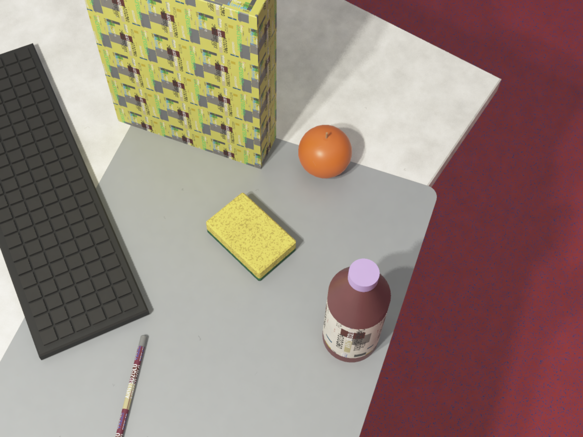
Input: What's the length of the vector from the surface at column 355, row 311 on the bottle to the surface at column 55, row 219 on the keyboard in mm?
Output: 400 mm
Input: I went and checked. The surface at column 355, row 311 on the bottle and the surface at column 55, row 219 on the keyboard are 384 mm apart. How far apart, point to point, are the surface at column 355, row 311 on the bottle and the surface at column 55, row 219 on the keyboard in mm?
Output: 384 mm
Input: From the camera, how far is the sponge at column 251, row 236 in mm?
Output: 971 mm
